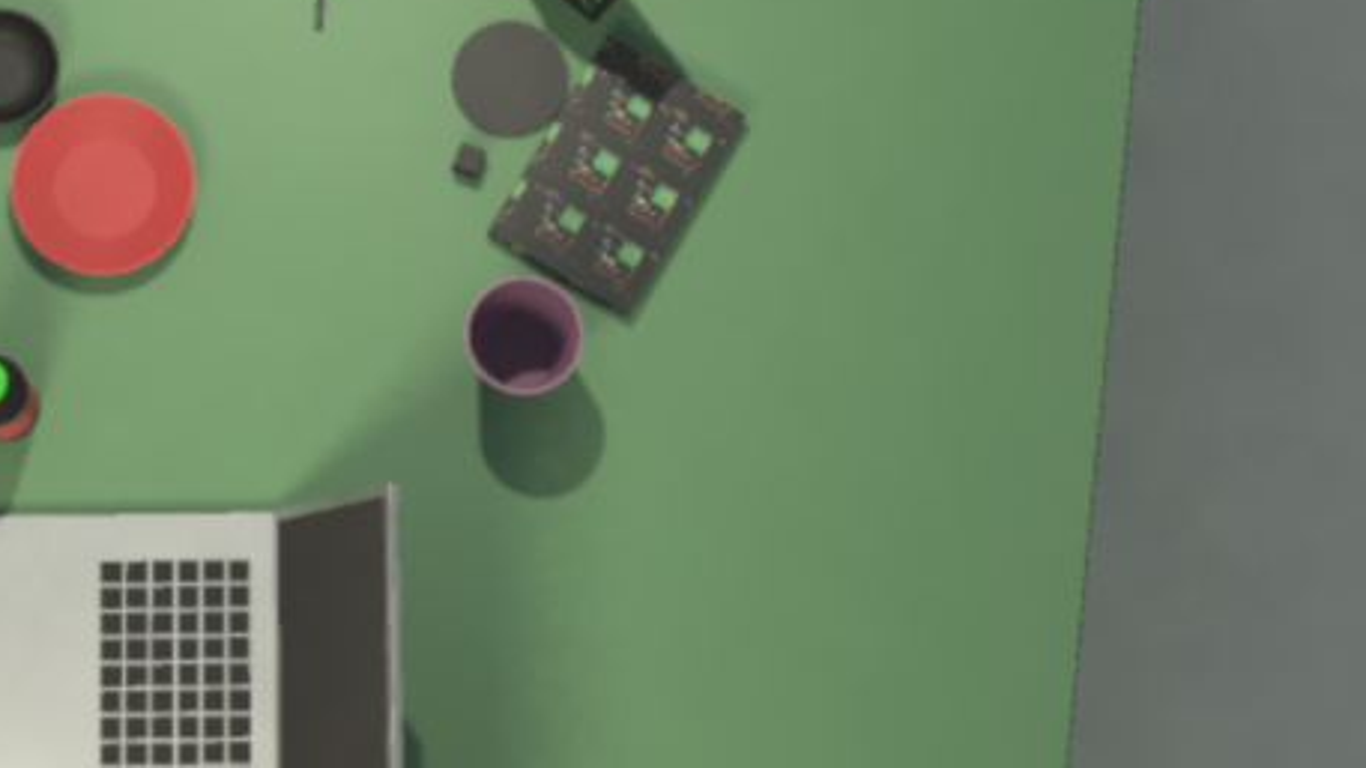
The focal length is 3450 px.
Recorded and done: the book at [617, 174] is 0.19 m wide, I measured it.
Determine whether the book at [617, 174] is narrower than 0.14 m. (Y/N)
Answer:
N
